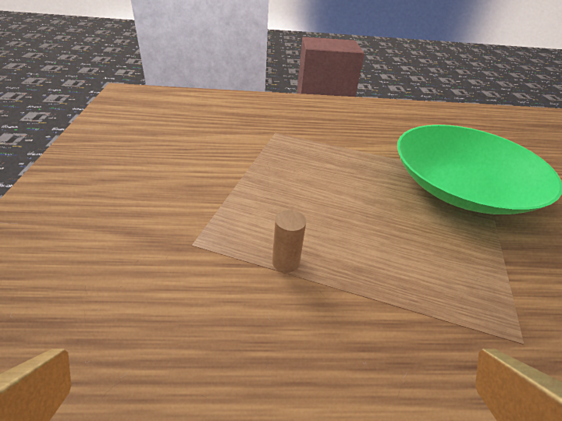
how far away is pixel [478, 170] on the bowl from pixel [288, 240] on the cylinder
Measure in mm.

316

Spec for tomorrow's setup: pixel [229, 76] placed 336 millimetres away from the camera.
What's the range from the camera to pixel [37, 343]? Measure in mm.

245

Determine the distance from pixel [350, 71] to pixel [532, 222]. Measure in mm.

1674

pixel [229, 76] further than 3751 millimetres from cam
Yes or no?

no

